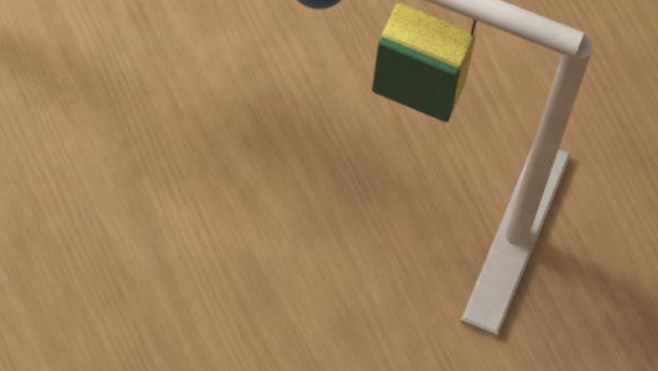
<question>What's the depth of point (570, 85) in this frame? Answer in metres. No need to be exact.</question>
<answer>1.9 meters.</answer>
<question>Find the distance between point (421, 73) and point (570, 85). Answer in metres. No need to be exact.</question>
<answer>0.1 meters.</answer>
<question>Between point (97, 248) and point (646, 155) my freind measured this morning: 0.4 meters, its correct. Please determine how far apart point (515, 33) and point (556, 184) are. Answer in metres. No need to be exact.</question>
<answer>0.4 meters.</answer>
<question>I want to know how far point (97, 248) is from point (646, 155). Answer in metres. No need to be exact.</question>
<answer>0.4 meters.</answer>
